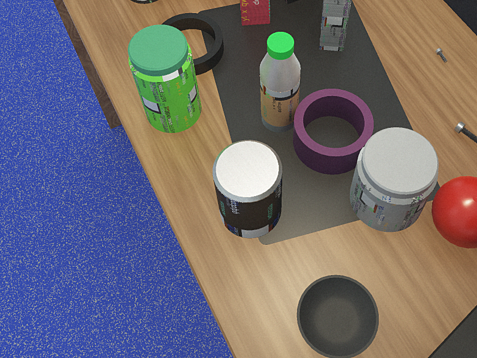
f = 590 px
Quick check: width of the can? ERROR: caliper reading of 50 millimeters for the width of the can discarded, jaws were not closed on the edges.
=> Looks like 70 millimeters.
